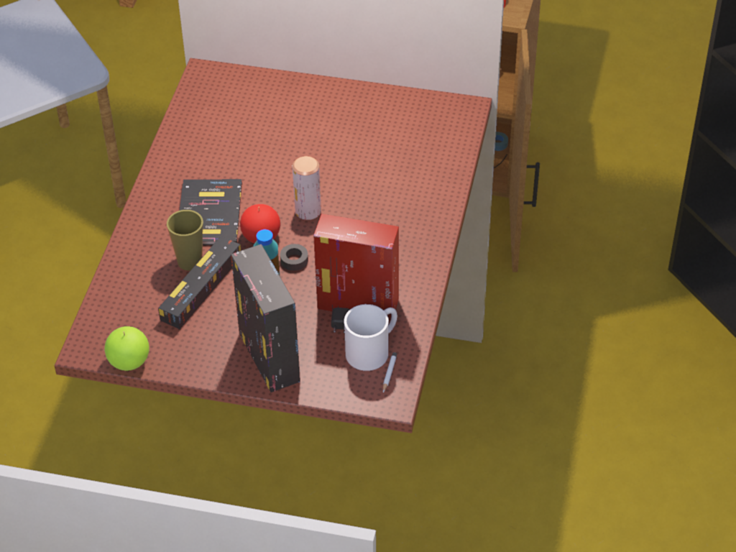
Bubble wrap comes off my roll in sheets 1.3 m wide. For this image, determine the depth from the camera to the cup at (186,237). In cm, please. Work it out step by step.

True size: about 11.7 cm
Edges: (184, 210), (184, 269)
Size in pixels = 269 - 210 = 59 px
Focal length: about 1650 px
Distance from the camera = focal length * true size / size in pixels = 1650 * 11.7 / 59 = 327.2 cm
